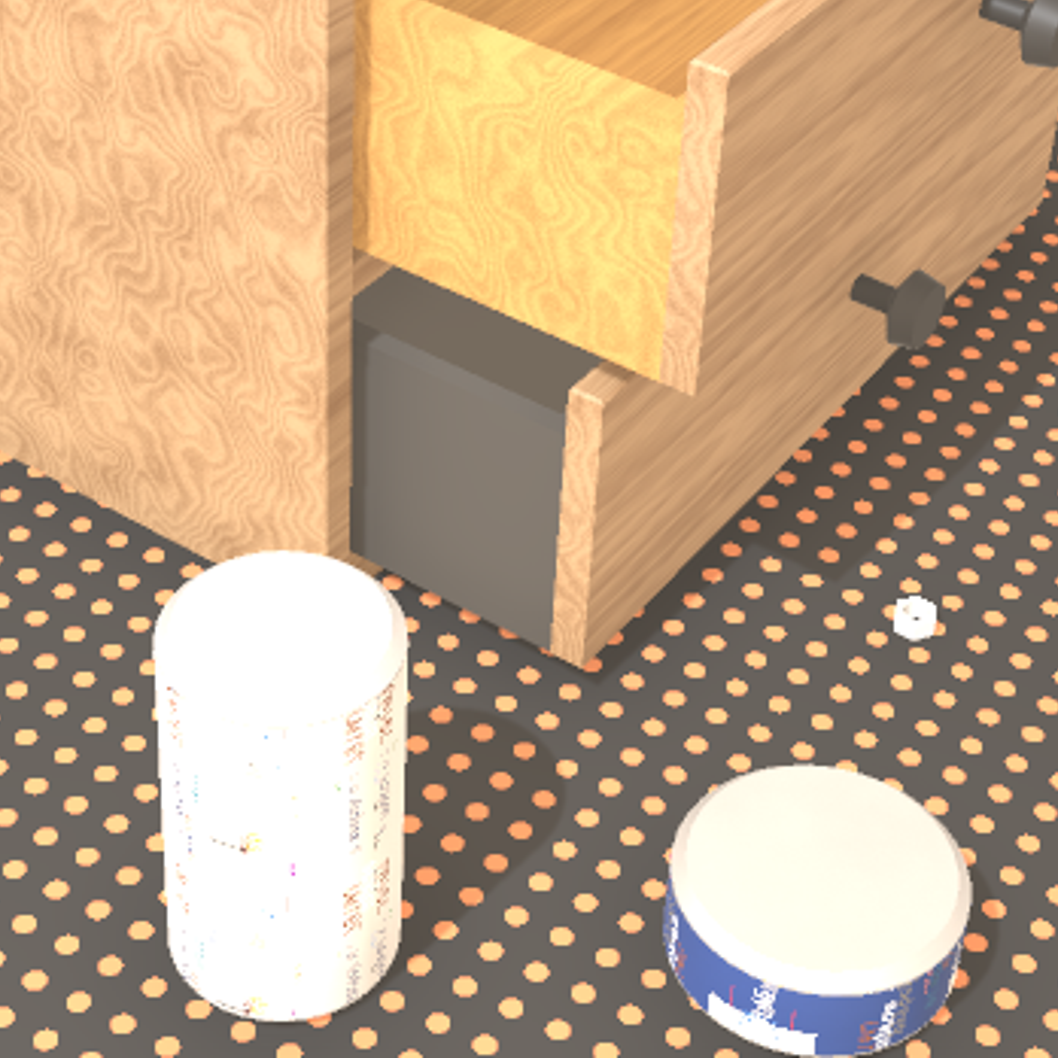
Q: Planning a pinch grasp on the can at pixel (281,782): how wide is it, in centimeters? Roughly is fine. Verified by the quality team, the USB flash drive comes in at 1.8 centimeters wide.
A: 6
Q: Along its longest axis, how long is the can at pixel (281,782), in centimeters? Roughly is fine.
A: 13
